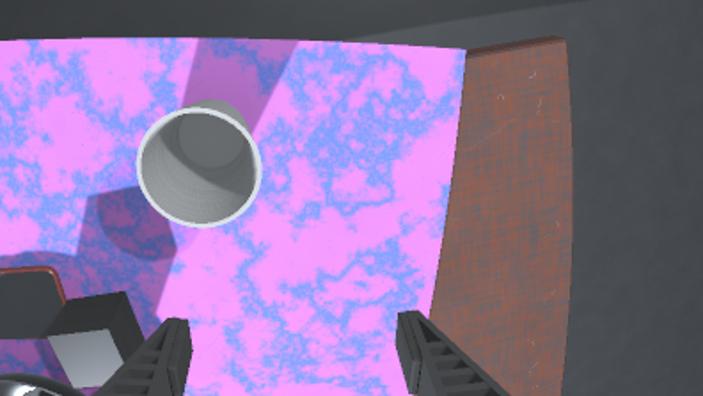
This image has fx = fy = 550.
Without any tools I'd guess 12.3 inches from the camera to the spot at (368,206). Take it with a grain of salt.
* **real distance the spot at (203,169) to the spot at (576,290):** 45.1 inches.
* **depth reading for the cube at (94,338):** 14.9 inches.
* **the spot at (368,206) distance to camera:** 16.8 inches.
